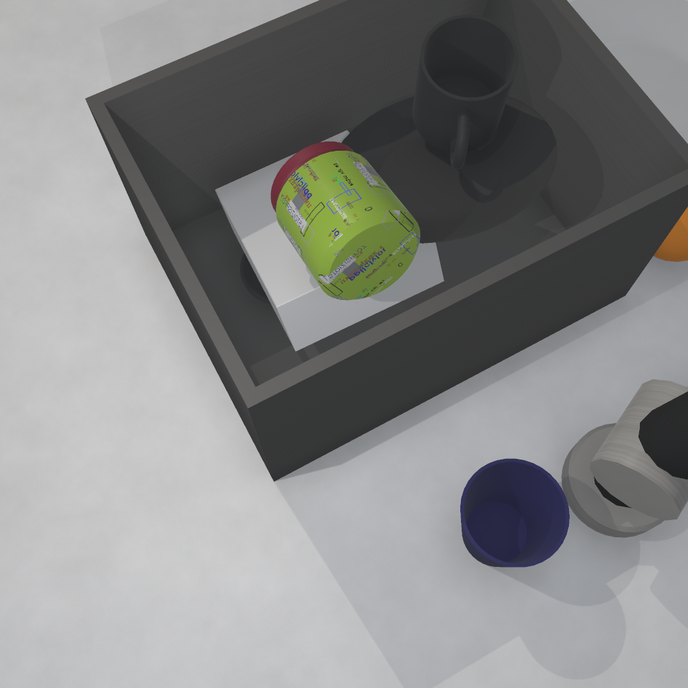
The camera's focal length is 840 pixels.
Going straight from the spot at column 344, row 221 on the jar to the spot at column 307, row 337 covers 15.4 cm.
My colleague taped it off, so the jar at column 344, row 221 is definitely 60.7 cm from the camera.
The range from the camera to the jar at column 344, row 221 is 60.7 cm.
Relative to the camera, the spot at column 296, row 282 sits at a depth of 71.3 cm.
